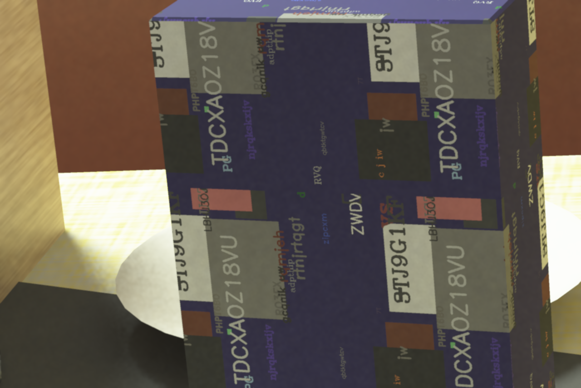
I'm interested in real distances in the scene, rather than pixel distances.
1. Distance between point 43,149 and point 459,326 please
41 cm
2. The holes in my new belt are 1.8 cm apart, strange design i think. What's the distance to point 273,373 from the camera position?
59.7 cm
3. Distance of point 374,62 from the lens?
55.9 cm
